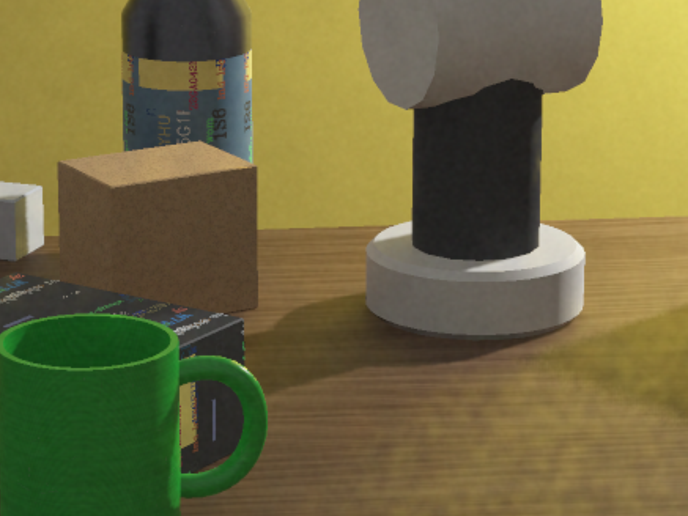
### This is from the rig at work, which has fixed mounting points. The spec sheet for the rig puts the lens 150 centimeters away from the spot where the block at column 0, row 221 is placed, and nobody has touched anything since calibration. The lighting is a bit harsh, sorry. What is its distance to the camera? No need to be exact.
150 centimeters

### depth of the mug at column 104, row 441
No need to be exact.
108 centimeters

